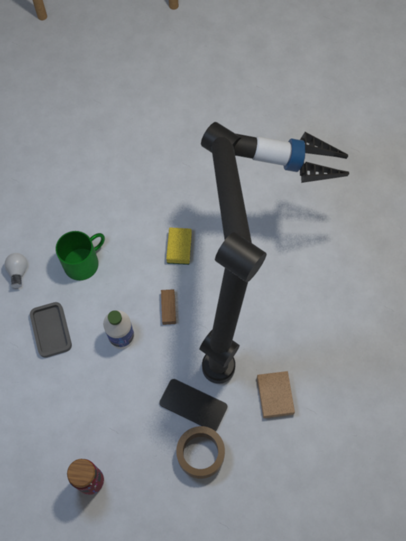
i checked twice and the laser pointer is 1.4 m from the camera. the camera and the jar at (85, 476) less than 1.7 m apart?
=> Yes
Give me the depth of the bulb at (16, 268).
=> Along the camera's viewing axis, the bulb at (16, 268) is 1.7 m out.
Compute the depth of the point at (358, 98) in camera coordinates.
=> The depth of the point at (358, 98) is 1.9 m.
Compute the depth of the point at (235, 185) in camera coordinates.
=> The distance from the camera to the point at (235, 185) is 1.3 m.
